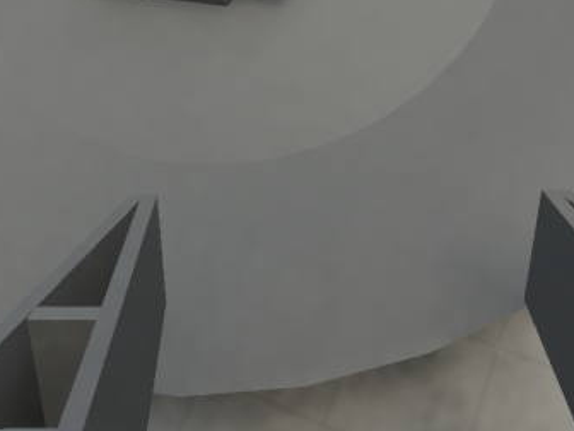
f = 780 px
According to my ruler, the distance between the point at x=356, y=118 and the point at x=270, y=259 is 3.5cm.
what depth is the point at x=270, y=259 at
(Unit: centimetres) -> 13.3cm
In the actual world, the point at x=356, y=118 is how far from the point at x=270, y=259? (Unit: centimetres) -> 3.5cm
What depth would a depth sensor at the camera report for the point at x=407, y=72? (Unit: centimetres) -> 15.2cm
